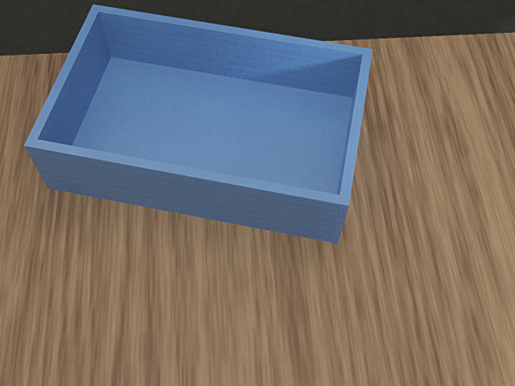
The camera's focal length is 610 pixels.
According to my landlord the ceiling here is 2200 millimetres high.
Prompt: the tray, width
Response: 81 millimetres

